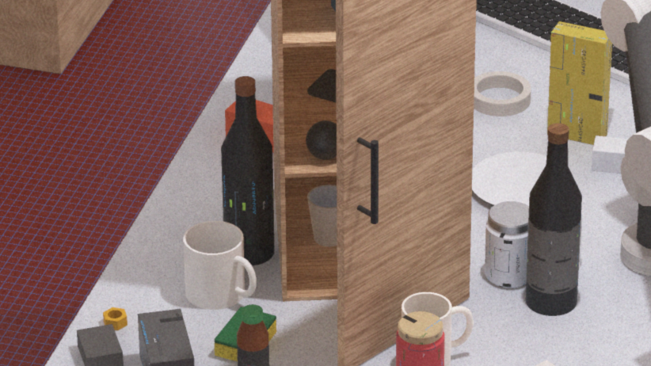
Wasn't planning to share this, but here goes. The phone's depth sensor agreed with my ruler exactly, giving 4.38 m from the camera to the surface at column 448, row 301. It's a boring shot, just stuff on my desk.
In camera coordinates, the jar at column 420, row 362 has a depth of 4.27 m.
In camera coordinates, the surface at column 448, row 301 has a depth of 4.38 m.
